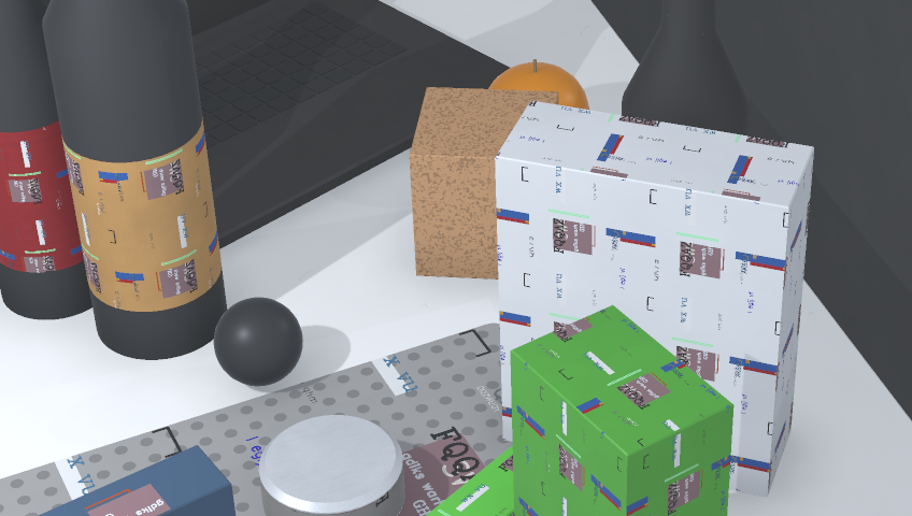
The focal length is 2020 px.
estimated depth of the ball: 126 cm
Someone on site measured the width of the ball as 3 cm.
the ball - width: 3 cm
